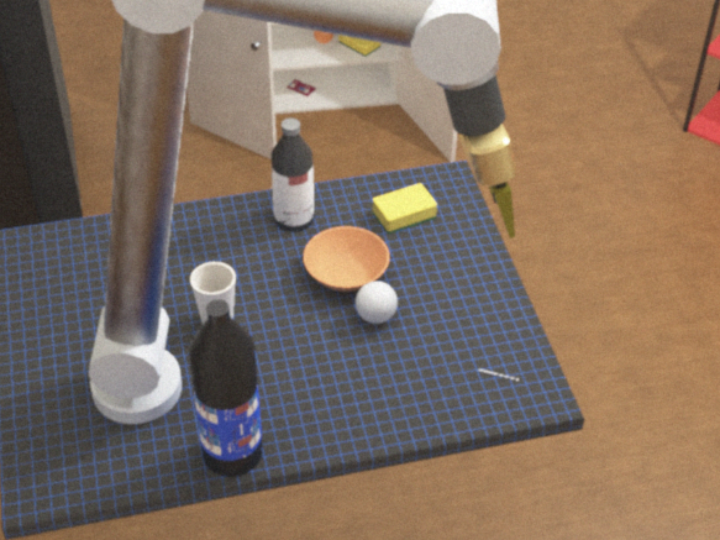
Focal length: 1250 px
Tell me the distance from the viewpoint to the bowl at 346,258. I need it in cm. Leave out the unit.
211

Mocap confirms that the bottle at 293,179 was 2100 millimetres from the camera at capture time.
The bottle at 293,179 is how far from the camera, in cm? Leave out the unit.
210

